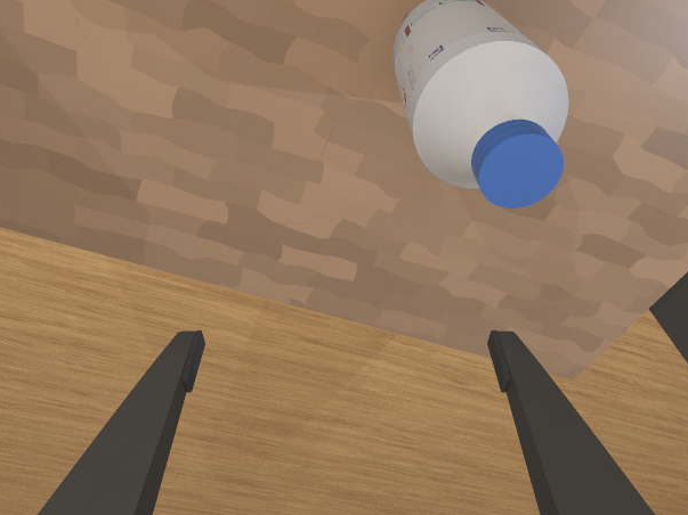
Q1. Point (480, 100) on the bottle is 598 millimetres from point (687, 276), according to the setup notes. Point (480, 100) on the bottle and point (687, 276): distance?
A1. 598 millimetres

